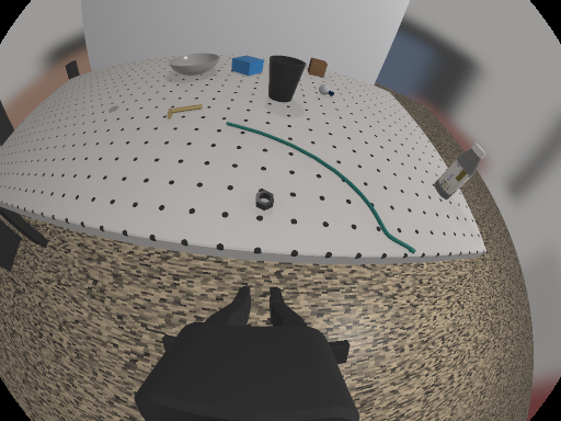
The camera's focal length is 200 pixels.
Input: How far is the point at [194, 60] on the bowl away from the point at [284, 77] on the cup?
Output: 0.339 meters.
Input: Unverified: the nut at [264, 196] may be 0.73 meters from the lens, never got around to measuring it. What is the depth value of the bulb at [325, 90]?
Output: 0.427 meters.
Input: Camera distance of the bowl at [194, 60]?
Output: 0.442 meters.
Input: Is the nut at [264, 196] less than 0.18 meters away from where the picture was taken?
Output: No.
